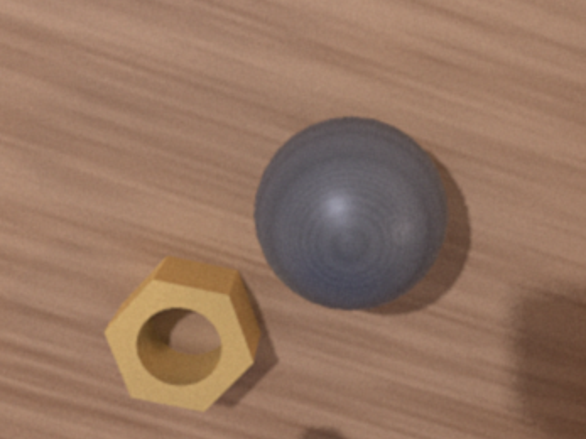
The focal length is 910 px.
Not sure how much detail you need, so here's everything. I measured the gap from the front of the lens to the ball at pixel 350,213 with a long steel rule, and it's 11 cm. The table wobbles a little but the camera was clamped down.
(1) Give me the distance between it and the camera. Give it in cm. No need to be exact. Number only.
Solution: 11
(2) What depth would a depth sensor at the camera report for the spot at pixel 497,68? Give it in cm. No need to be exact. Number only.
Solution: 13
